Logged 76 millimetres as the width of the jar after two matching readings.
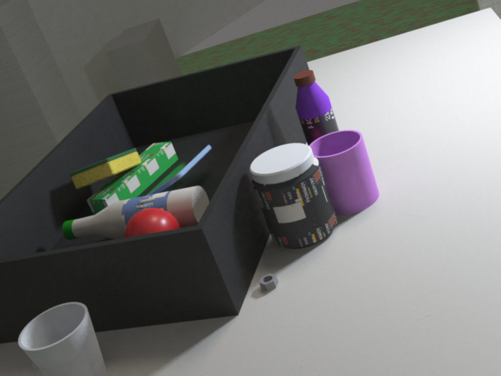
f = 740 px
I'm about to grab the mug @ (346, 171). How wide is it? Approx. 57 millimetres.
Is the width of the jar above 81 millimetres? No.
